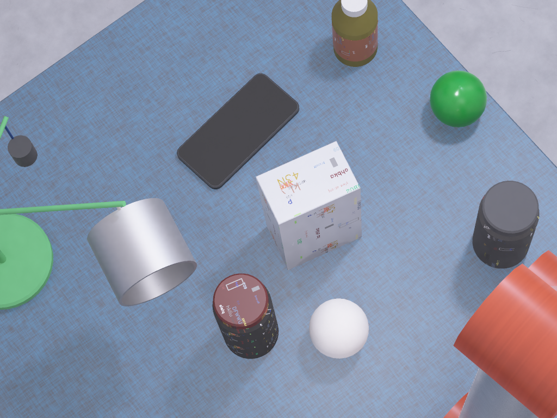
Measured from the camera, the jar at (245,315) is 1.4 m away.
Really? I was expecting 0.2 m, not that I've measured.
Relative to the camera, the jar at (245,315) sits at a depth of 1.4 m.
